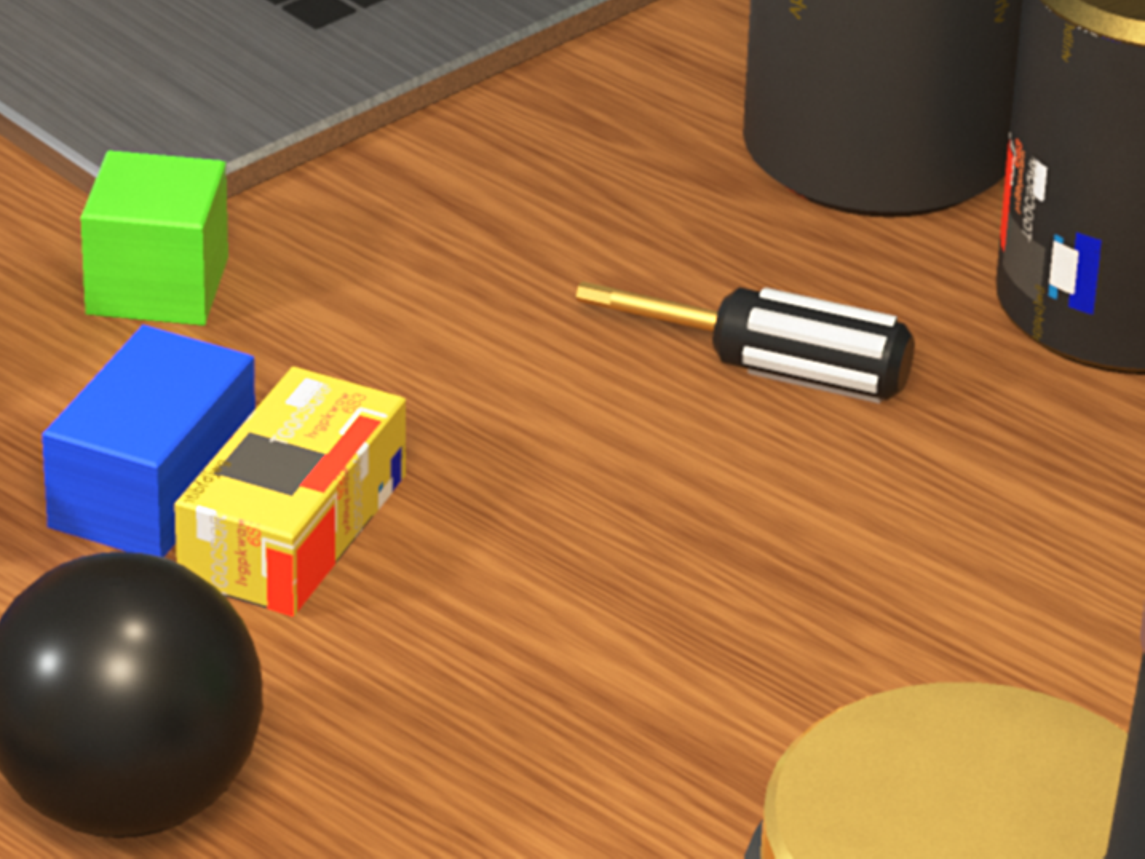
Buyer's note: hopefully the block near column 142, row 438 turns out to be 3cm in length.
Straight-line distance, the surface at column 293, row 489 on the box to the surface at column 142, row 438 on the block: 4cm.
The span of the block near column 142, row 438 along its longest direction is 6cm.
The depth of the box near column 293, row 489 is 110cm.
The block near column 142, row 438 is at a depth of 111cm.
